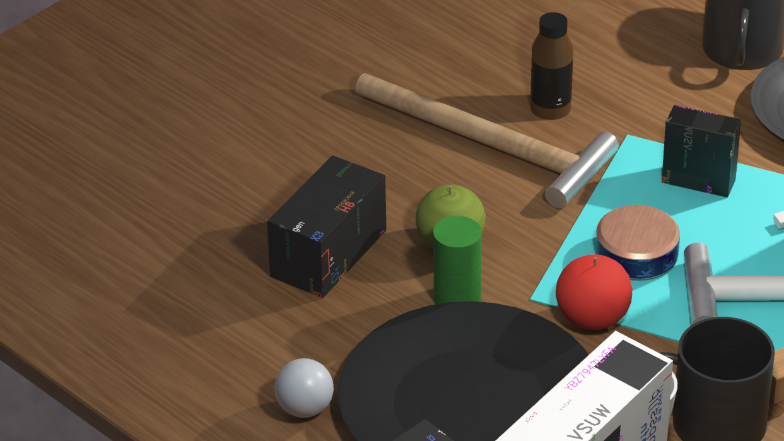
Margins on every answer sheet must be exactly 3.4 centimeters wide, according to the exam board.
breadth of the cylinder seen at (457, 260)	5 centimeters
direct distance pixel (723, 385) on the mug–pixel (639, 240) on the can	28 centimeters
